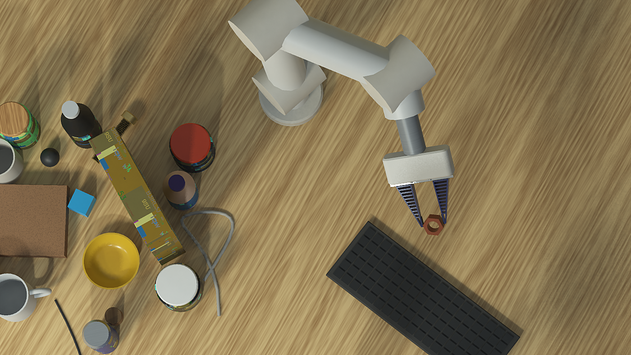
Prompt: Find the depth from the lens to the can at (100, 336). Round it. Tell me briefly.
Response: The depth is 3.5 metres.

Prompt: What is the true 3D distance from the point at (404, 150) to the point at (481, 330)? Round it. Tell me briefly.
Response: About 0.4 metres.

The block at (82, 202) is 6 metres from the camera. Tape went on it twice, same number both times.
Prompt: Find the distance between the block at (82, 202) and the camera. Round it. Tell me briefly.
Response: That's 6 metres.

